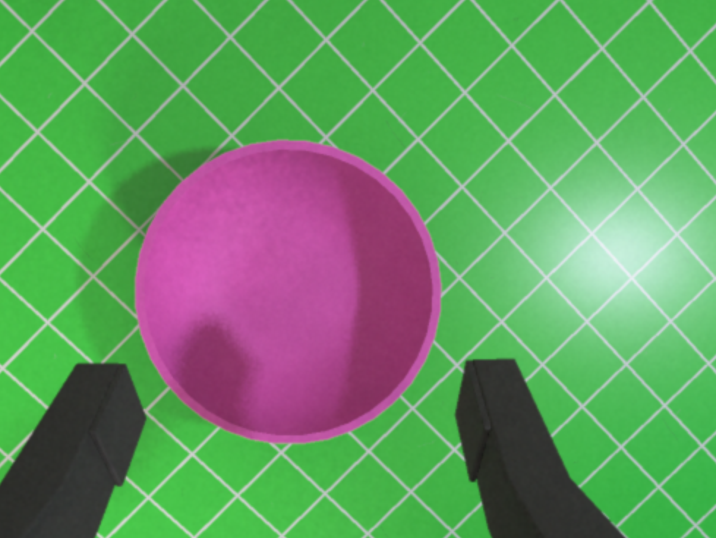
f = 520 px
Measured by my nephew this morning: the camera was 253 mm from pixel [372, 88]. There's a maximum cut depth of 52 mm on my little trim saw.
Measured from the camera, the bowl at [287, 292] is 249 mm away.
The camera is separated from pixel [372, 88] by 253 mm.
